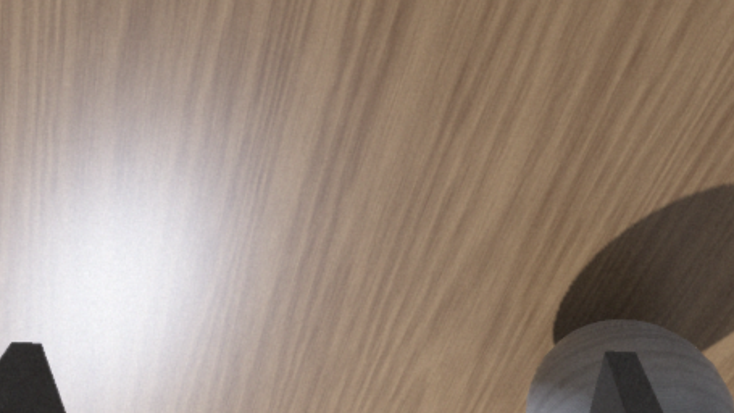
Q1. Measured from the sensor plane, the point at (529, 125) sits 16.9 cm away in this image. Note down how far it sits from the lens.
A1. 16.9 cm

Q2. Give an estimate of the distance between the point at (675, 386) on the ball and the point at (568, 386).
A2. 2.5 cm

